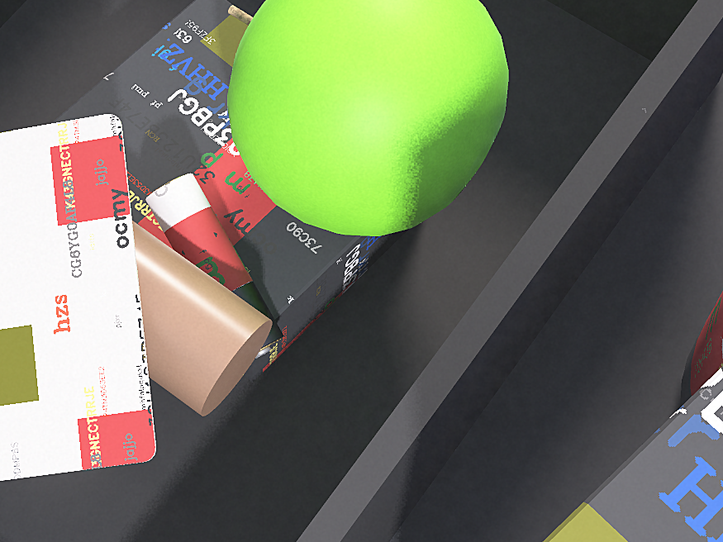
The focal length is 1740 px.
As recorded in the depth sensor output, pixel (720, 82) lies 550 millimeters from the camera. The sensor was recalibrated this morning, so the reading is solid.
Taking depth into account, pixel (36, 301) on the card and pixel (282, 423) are 91 millimeters apart.
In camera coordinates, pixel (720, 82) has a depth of 550 millimeters.
